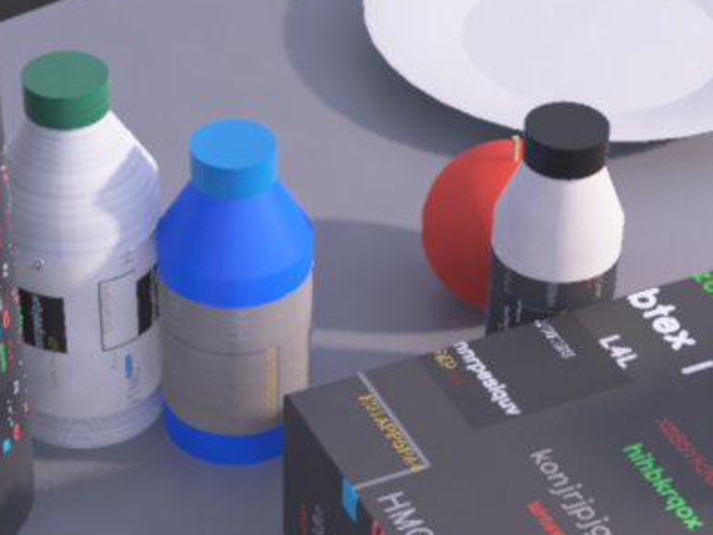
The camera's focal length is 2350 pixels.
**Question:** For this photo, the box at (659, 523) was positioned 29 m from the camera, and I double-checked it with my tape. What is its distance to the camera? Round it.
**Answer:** It looks closer to 29in, so I'd double-check that 29 m.

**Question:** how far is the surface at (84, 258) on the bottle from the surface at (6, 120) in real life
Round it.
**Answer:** 9in.

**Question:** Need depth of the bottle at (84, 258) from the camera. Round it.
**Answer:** 32in.

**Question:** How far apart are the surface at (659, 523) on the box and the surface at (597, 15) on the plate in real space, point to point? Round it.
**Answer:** 16in.

